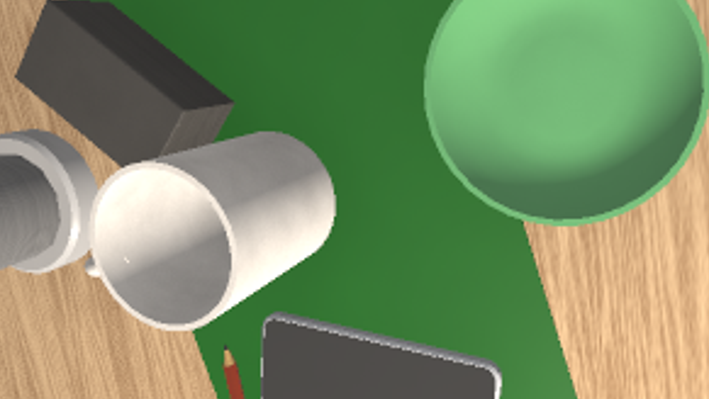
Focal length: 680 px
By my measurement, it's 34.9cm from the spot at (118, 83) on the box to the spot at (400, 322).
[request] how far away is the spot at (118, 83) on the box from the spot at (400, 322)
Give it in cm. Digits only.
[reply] 34.9
